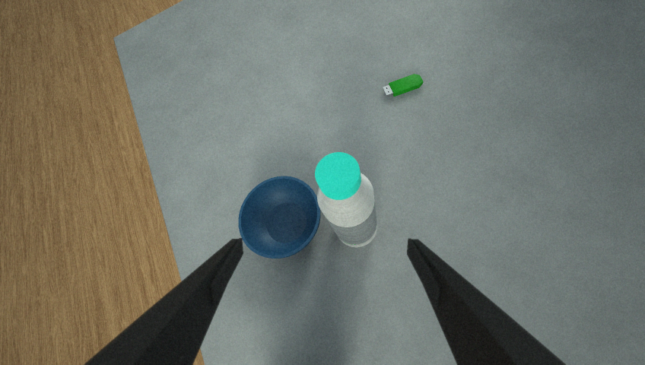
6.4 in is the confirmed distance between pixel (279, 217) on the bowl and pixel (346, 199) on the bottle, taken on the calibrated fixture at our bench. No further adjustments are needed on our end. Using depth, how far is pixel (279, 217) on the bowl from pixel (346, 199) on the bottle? 6.4 in
